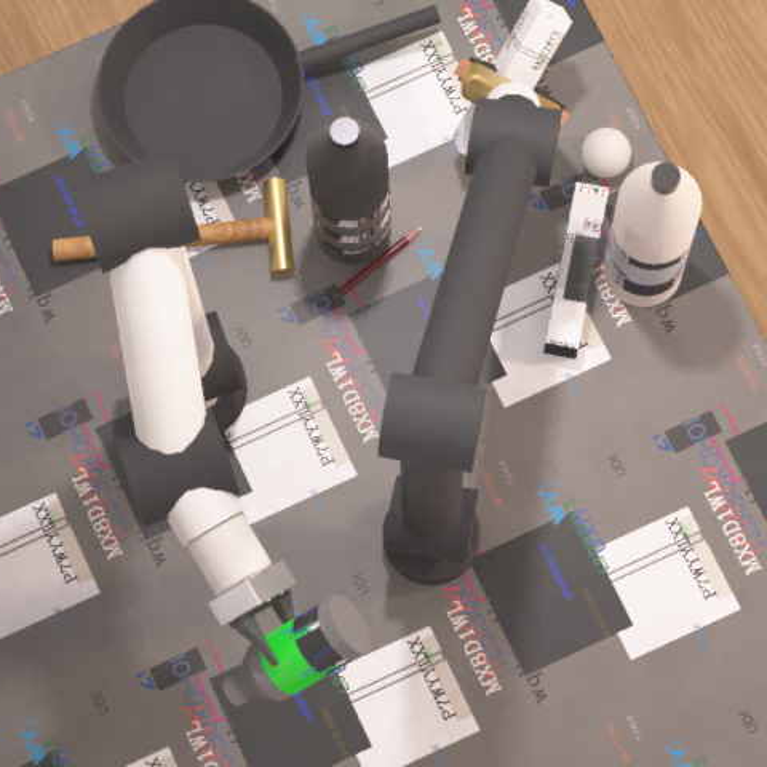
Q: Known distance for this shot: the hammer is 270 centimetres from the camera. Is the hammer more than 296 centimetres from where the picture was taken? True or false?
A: false
